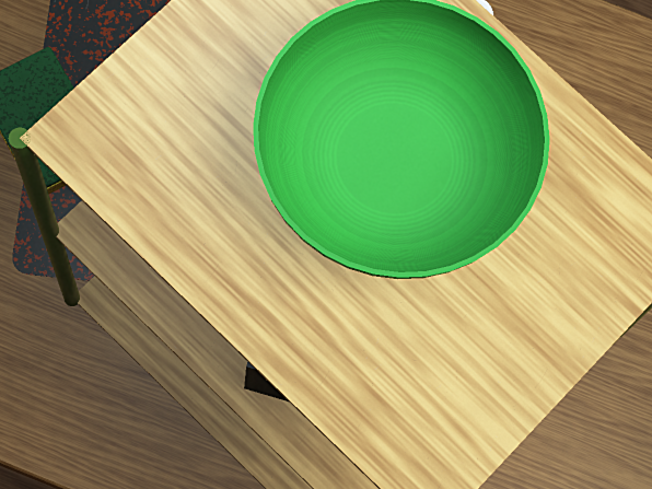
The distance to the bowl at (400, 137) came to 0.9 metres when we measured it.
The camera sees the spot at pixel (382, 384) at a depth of 0.869 metres.
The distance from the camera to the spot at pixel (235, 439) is 1.208 metres.
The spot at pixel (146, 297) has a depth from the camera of 1.051 metres.
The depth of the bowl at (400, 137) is 0.9 metres.
